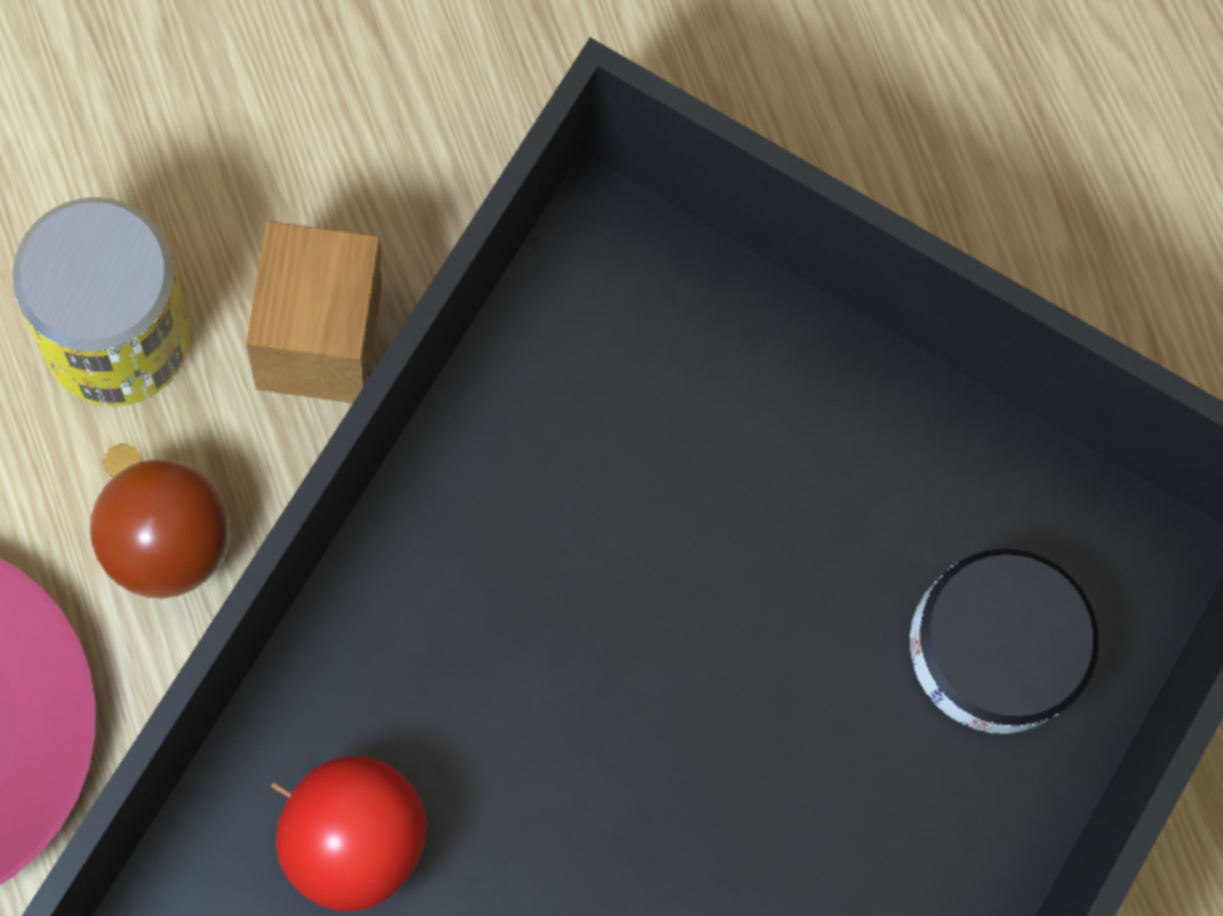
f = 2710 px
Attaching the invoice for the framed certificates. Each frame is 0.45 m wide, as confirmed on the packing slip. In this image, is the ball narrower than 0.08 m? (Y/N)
Y
